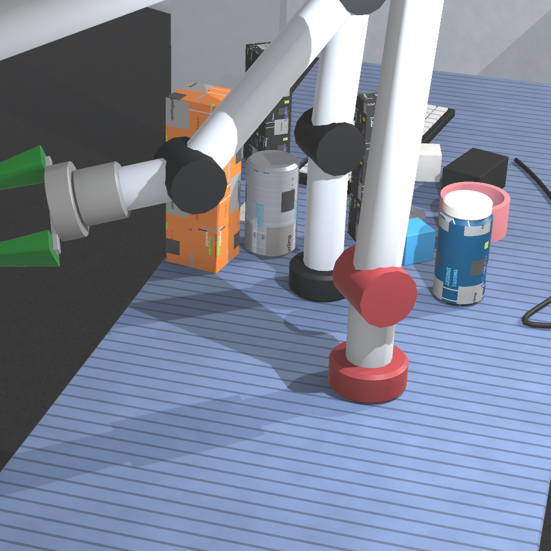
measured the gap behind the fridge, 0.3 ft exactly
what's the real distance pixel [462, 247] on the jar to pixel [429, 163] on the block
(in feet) 1.2 ft.
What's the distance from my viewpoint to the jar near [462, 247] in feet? 5.3 ft.
